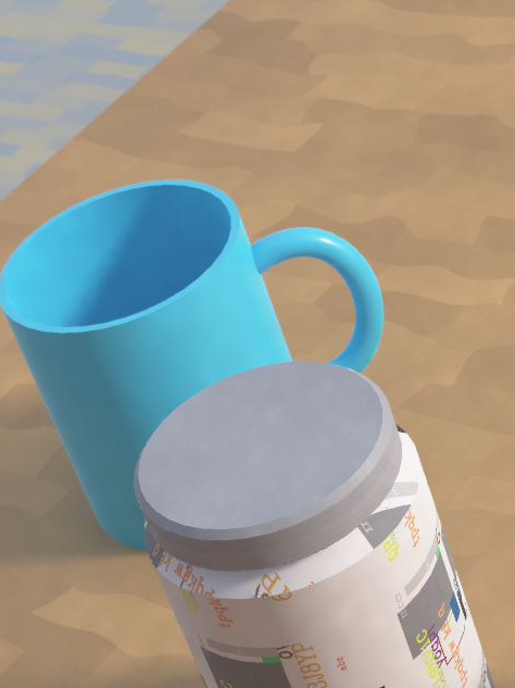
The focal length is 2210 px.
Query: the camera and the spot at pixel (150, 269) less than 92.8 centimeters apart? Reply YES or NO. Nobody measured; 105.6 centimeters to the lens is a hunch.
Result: YES
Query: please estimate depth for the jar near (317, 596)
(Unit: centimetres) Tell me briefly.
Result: Looks like 57.4 centimeters.
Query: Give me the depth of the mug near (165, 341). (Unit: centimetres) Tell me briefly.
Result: It's roughly 71.1 centimeters from the lens.
